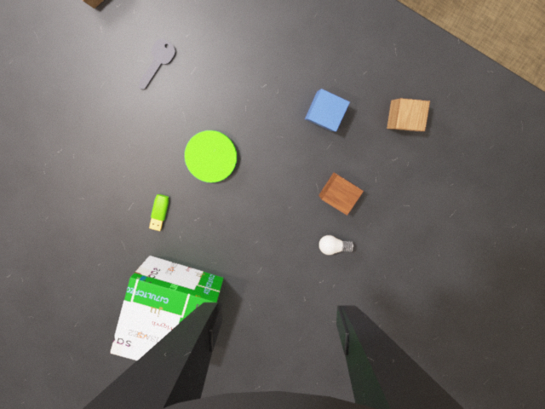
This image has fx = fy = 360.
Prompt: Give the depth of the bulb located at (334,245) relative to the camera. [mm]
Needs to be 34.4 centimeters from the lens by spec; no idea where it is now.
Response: 384

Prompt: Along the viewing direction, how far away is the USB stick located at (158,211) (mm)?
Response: 386

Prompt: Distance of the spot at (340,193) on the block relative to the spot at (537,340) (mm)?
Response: 316

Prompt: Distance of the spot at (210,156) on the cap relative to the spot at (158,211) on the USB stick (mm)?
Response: 84

